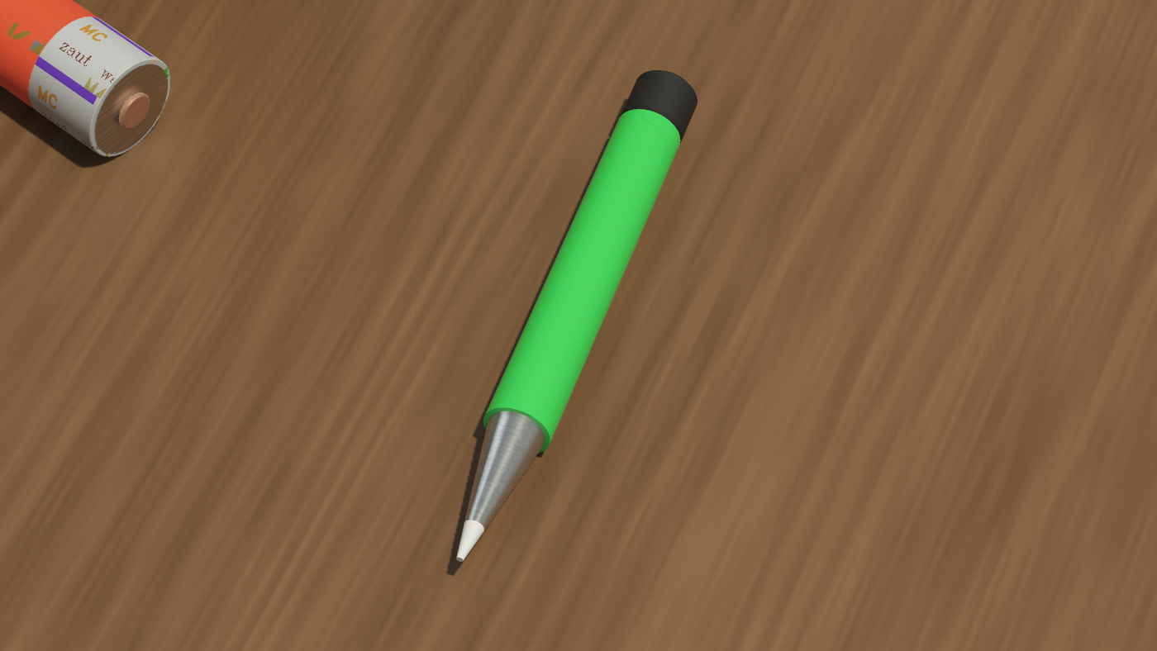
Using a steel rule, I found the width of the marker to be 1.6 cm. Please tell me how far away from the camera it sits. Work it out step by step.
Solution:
True size ~ 1.6 cm (as stated)
Edges: (535, 303), (597, 331)
Apparent size = sqrt((597 - 535)**2 + (331 - 303)**2) = 68 px
Focal length ~ 3640 px
Depth = focal length * true size / apparent size = 3640 * 1.6 / 68 = 85.6 cm
